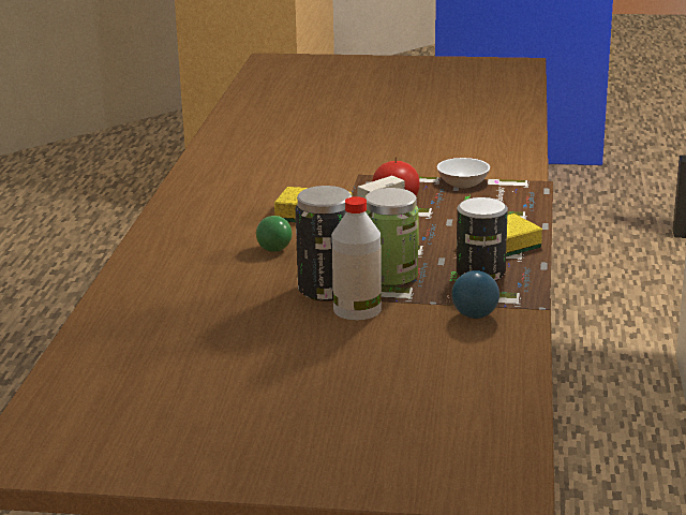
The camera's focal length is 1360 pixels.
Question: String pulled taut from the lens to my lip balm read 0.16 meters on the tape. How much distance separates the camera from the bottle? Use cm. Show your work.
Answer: True span ≈ 6.5 cm
Endpoints: (332, 258), (379, 258)
Span in the image = 379 − 332 = 47 px
Depth = focal length × true span / span in the image = 1360 × 6.5 / 47 = 188.1 cm
